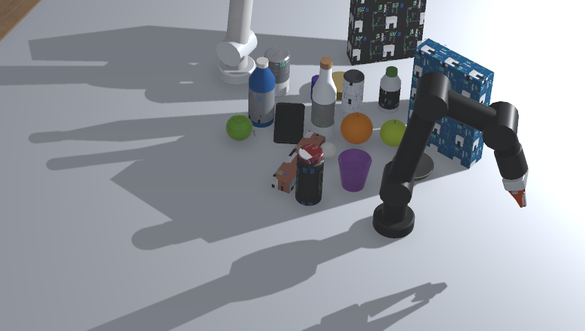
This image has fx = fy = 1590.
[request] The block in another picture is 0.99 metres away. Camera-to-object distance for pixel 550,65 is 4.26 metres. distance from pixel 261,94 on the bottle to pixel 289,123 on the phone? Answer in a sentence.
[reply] A straight line from pixel 261,94 on the bottle to pixel 289,123 on the phone would be 0.12 metres long.
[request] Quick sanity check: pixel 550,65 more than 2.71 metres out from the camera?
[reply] Yes
